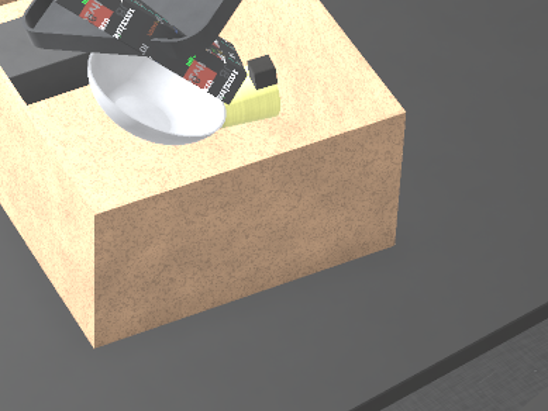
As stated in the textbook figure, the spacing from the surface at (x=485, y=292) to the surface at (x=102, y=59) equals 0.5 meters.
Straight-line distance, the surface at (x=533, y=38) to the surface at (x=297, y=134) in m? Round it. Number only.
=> 0.3
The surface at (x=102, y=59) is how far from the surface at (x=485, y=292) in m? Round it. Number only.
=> 0.5
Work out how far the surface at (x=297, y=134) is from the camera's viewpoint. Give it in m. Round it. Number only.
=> 4.1
